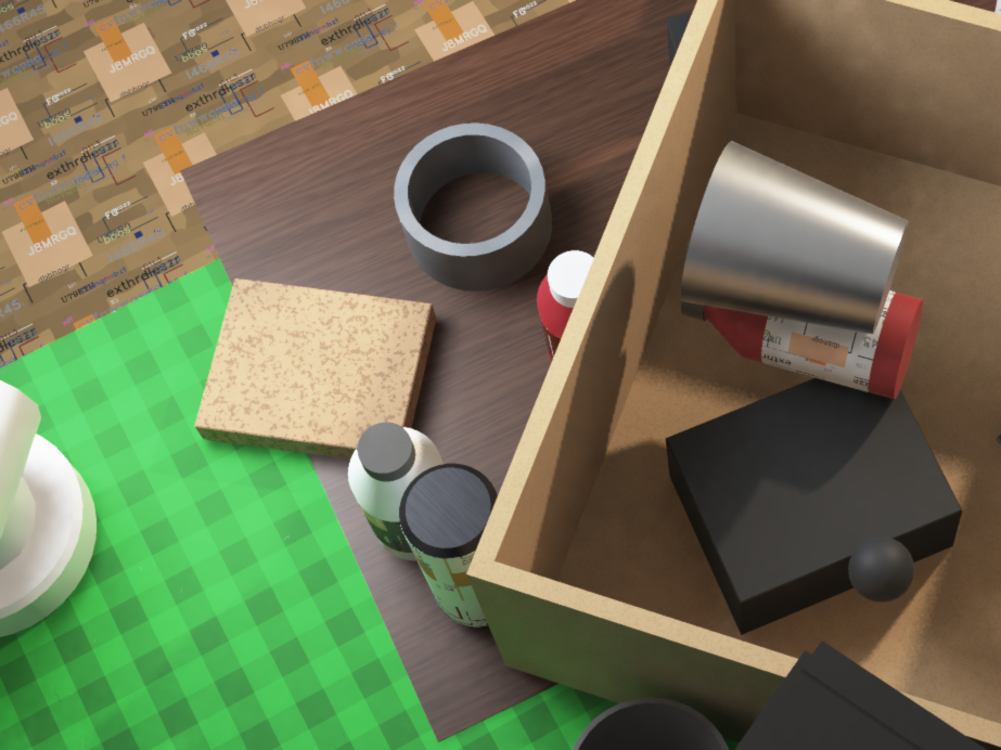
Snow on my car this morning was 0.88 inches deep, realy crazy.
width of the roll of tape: 4 inches.
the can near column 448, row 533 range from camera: 41 inches.
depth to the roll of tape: 50 inches.
